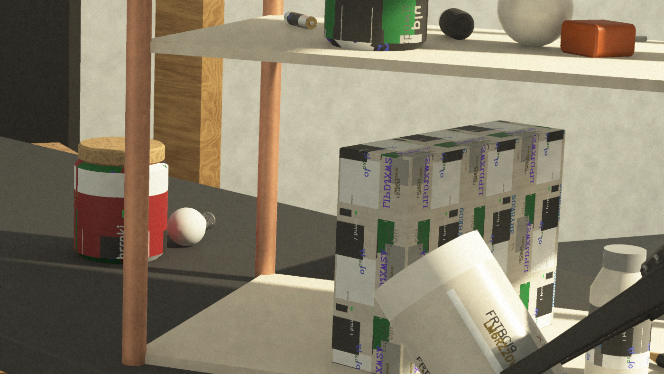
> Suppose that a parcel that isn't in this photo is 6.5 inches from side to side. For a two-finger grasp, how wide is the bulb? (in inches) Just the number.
1.4
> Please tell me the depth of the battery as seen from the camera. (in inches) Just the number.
50.1
